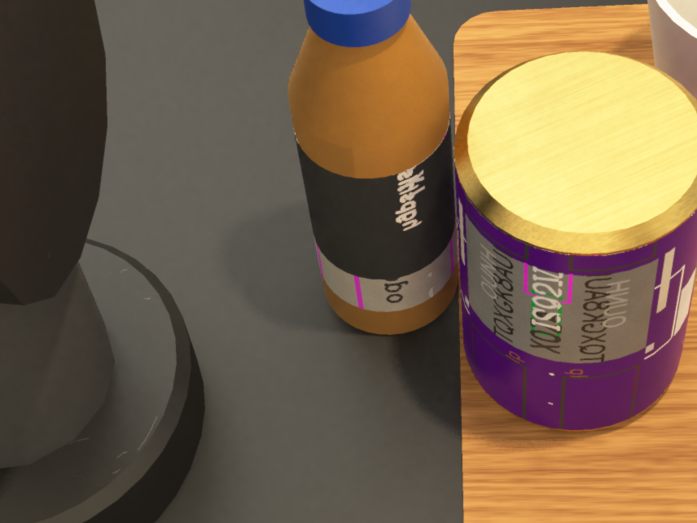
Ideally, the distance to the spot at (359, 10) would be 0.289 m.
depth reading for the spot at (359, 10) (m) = 0.392
